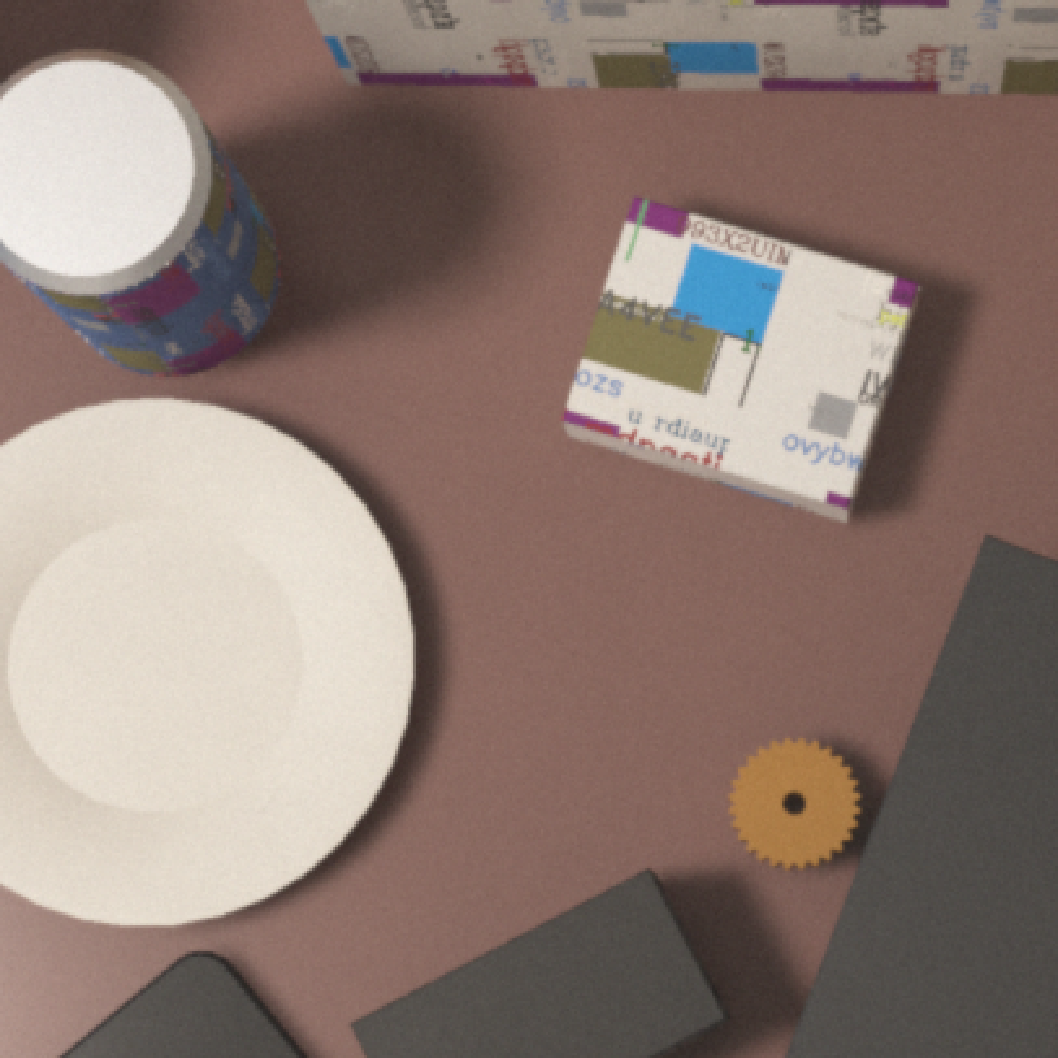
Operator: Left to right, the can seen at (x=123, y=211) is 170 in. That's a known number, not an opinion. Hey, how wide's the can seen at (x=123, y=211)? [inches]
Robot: That 170 in doesn't fit this picture. I'd estimate 2.5 in.
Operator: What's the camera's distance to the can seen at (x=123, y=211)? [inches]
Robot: 35.8 in
